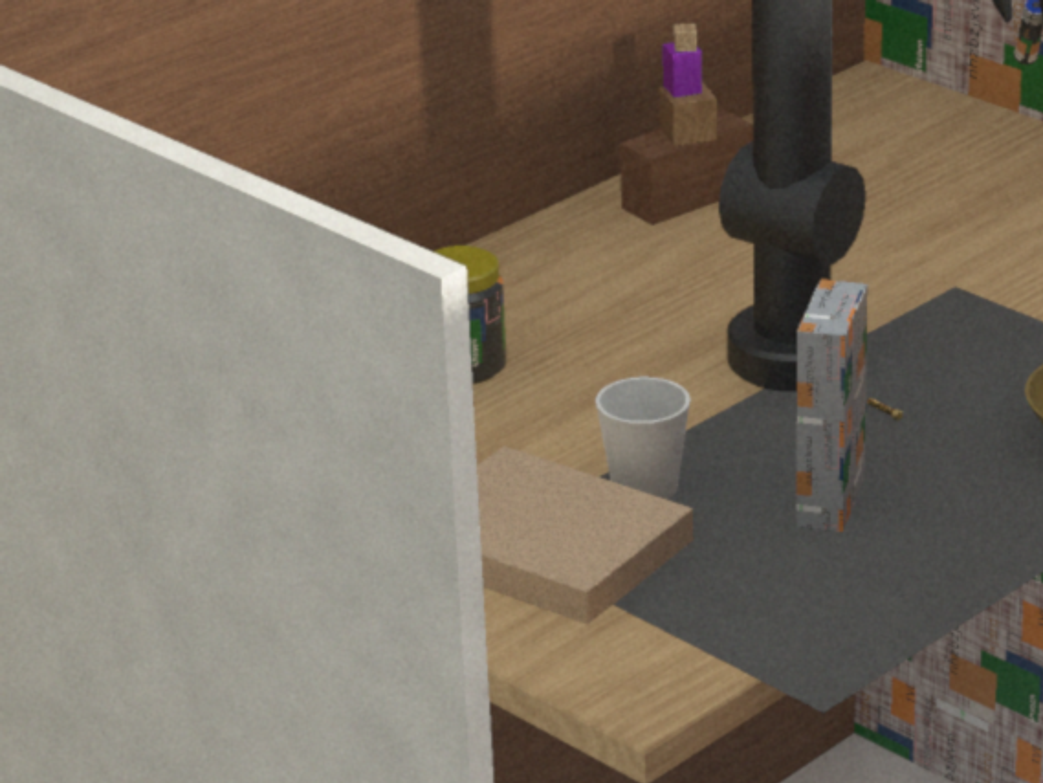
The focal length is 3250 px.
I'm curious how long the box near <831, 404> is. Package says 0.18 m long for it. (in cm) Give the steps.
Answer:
Physical size = 18.0 cm (your figure)
Answer: 18.0 cm
